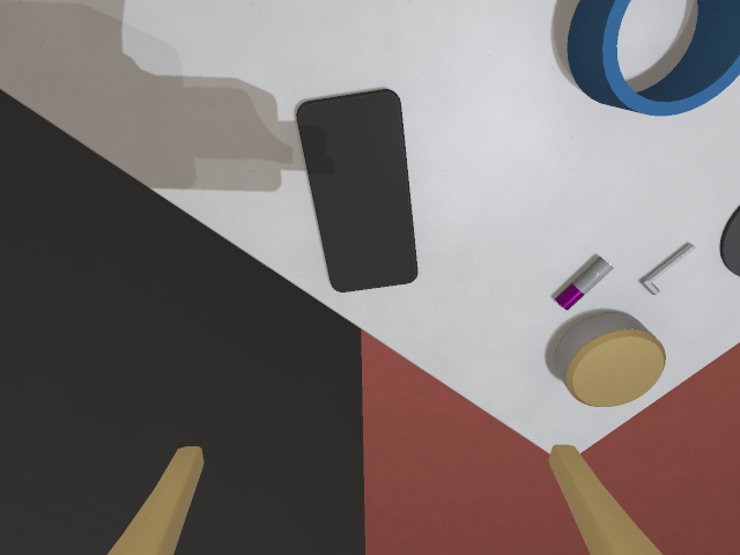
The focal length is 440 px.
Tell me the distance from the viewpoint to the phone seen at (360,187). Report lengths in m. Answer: 0.327 m.
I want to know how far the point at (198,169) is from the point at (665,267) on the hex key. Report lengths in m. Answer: 0.38 m.
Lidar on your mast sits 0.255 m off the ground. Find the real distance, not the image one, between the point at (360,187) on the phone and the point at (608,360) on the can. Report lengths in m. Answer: 0.253 m.
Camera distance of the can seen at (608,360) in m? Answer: 0.374 m.
